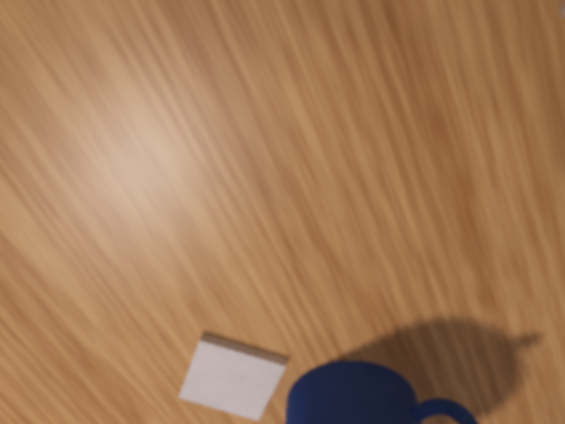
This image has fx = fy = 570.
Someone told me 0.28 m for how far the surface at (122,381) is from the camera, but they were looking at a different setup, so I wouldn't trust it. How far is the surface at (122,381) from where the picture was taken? around 0.38 m
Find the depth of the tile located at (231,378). around 0.36 m
